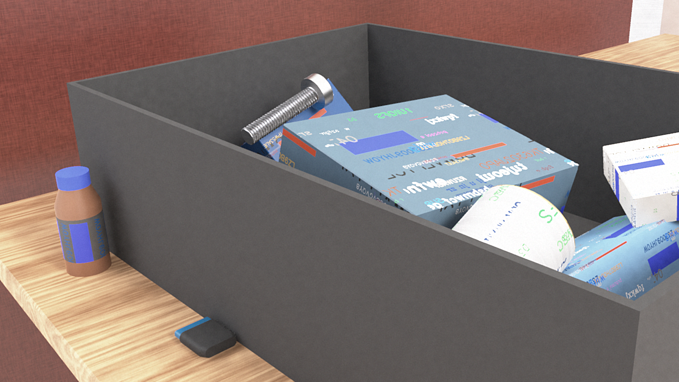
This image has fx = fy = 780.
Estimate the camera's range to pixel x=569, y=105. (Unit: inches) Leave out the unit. 31.3
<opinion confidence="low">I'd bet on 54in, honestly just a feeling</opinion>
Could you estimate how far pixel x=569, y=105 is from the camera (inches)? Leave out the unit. 31.3
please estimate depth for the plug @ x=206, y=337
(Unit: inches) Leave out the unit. 24.4
